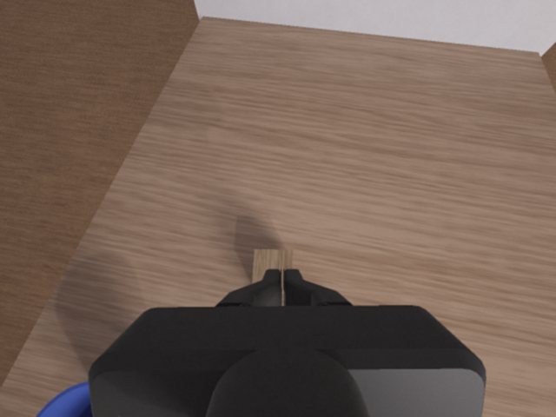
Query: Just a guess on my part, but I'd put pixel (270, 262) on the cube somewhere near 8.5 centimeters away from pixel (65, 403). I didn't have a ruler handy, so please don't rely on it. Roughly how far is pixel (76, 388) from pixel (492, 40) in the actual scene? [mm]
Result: 862 millimeters.
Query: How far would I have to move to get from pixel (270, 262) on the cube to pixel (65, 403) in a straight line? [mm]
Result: 214 millimeters.
